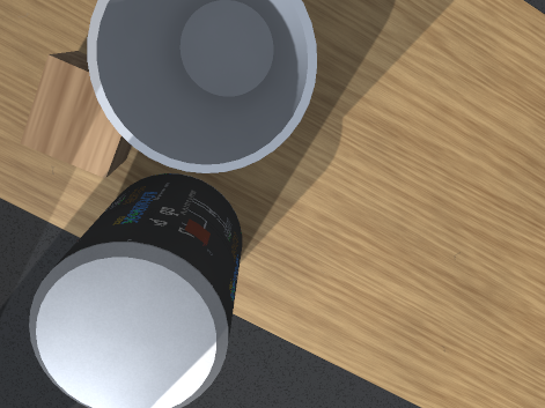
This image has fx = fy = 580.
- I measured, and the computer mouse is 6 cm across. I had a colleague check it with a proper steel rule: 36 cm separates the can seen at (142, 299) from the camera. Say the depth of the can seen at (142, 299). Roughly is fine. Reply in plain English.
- 36 cm from the camera.
